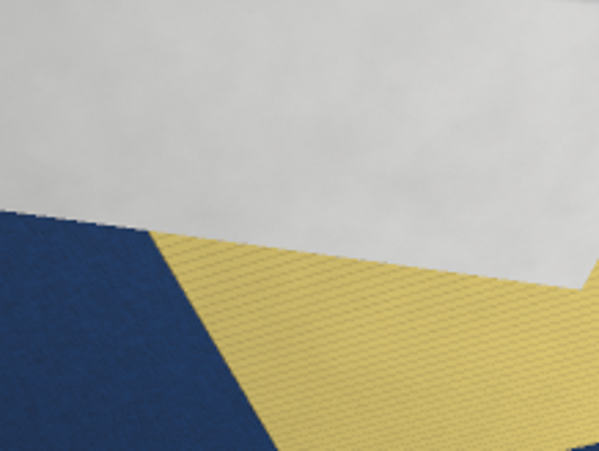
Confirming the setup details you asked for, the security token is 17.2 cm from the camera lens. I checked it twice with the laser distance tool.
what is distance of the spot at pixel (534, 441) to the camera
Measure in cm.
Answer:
Depth: 66.5 cm.
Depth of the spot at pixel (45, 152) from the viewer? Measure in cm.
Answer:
That's 47.3 cm.
